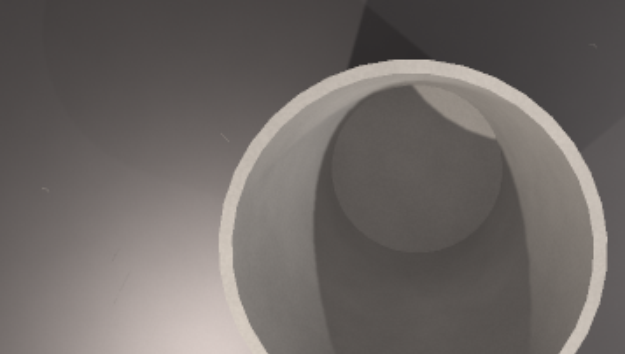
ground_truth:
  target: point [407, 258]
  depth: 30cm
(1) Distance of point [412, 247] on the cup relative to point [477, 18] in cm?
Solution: 7.6
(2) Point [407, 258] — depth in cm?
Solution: 30
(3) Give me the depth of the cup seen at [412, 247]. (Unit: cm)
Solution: 30.4
